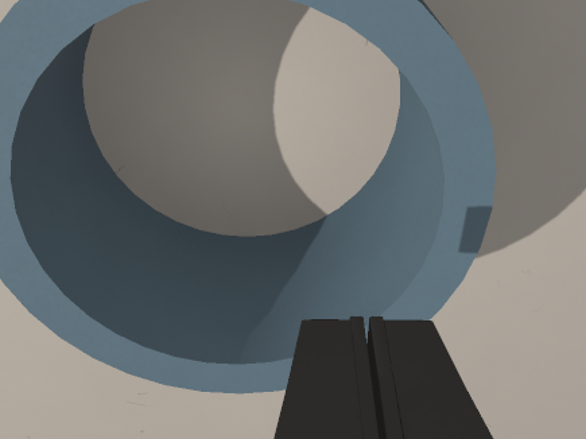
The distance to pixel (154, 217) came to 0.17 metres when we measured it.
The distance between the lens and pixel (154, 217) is 0.17 metres.
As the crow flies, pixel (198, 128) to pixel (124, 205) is 0.027 metres.
